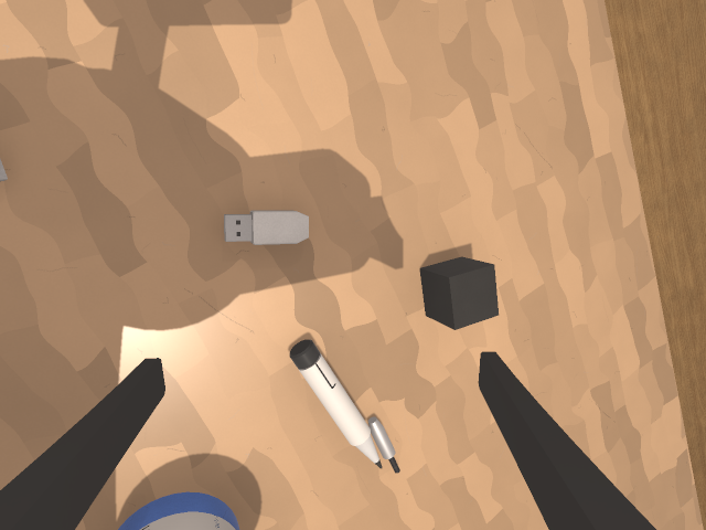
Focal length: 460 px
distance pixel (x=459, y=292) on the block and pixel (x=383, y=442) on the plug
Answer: 9.5 centimeters
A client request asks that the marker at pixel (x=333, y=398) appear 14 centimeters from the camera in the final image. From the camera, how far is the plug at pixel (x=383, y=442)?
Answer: 25.3 centimeters
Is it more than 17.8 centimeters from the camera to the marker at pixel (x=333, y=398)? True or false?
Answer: true
